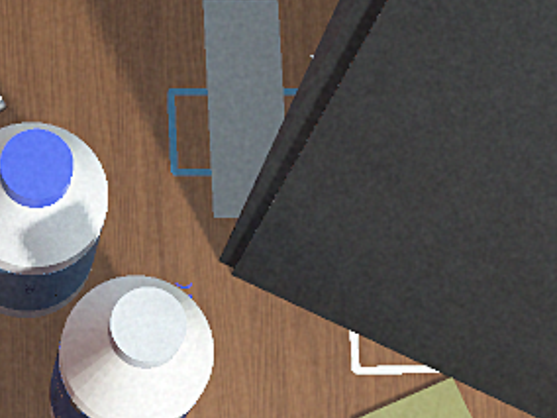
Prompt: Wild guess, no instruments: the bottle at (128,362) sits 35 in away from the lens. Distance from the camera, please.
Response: 28.5 in

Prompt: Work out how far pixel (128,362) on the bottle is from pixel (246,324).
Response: 6.7 in

